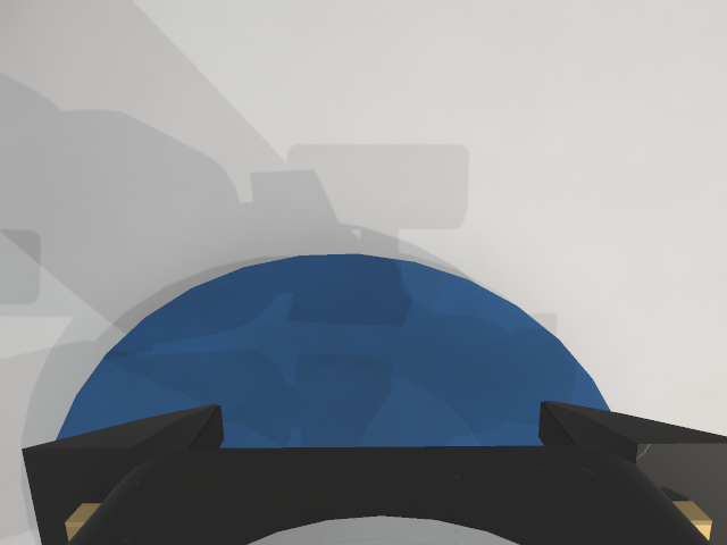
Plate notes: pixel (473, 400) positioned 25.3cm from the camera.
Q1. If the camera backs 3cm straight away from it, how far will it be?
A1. It works out to 28.3cm.

